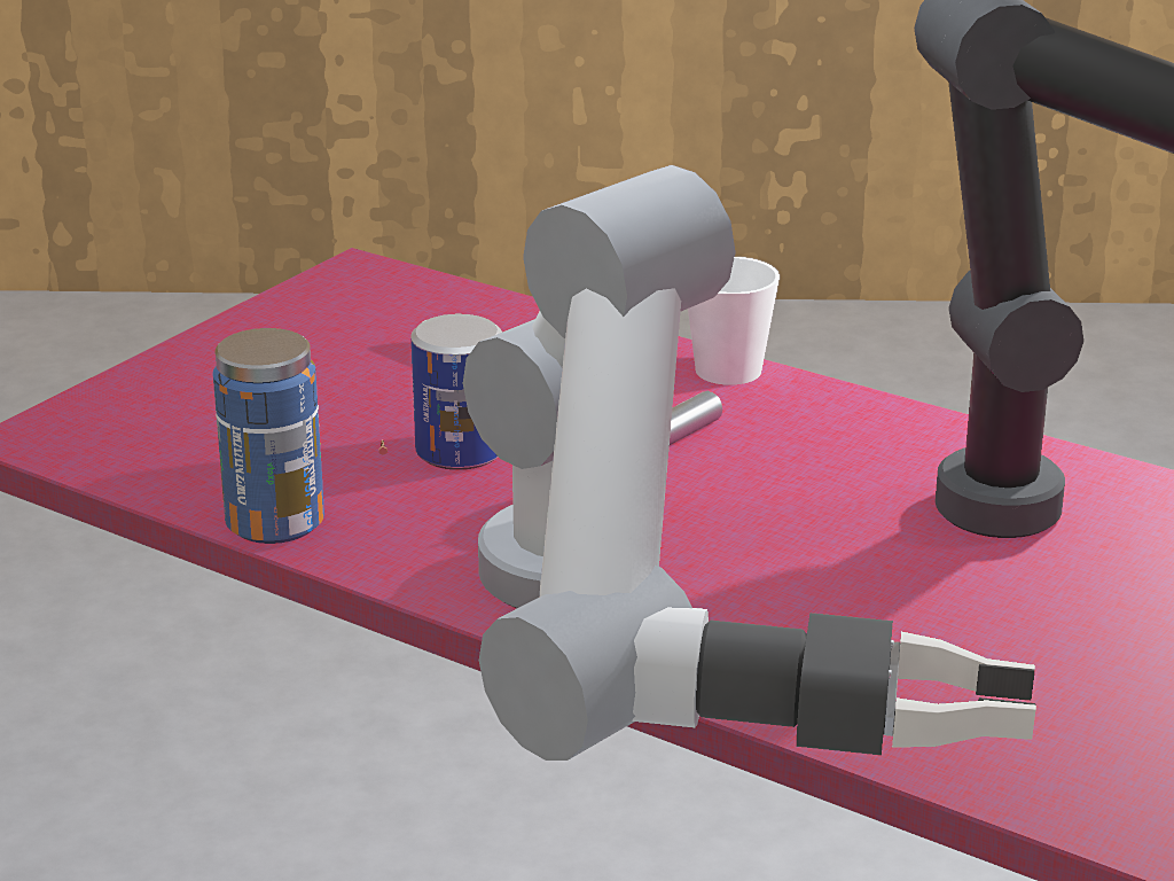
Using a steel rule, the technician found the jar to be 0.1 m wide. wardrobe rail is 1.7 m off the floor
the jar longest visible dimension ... 0.22 m
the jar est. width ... 0.1 m
